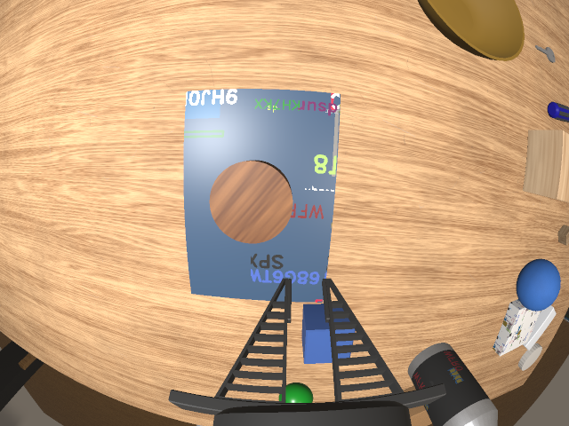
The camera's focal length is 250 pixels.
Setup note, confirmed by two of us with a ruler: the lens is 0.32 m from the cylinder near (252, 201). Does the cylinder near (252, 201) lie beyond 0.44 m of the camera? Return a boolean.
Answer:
False
